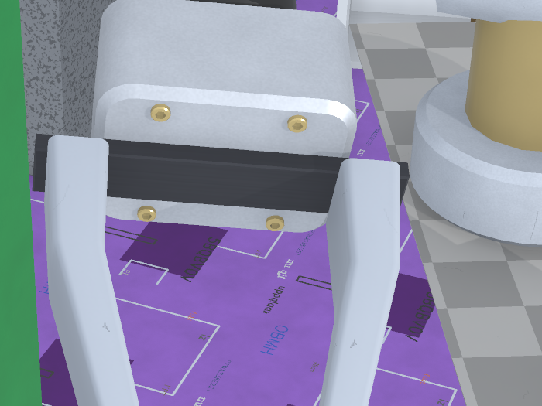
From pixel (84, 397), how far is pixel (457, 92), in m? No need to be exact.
Around 0.36 m.
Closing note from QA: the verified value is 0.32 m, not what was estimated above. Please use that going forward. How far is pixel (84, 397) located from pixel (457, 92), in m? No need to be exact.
It comes to 0.32 m.
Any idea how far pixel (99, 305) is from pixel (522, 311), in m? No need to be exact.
I get 0.26 m.
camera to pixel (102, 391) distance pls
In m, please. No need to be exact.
0.3 m.
